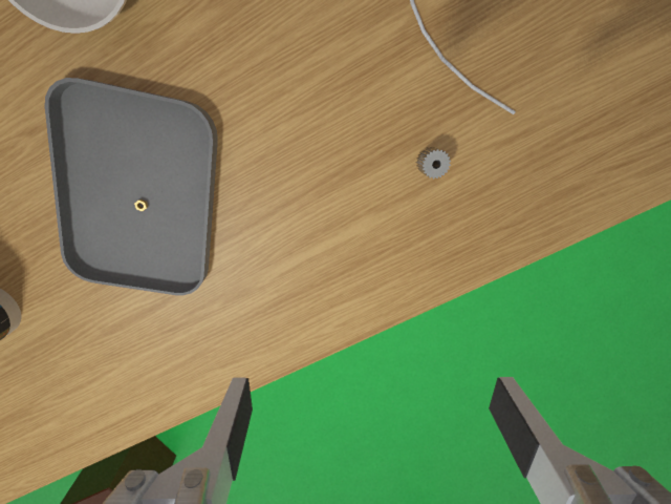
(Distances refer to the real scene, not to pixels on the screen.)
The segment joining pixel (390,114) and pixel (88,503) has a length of 174 centimetres.
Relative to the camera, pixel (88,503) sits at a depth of 127 centimetres.
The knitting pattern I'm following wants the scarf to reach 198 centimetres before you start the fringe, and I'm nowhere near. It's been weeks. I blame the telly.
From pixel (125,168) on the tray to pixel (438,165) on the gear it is 29.7 centimetres.
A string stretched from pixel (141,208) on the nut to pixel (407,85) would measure 28 centimetres.
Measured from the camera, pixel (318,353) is 42 centimetres away.
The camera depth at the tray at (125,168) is 32.1 centimetres.
